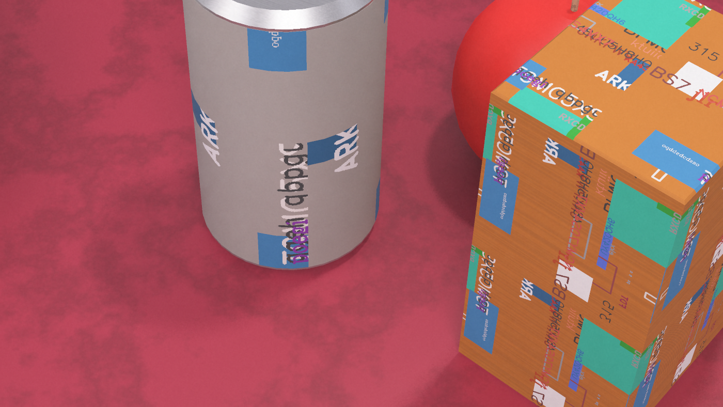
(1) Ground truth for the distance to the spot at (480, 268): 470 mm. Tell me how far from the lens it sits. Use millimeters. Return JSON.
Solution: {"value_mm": 470}
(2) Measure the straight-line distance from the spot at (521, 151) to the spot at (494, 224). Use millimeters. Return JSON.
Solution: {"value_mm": 38}
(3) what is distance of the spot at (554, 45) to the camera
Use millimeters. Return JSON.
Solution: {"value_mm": 426}
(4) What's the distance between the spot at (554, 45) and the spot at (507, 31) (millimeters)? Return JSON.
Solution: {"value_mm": 95}
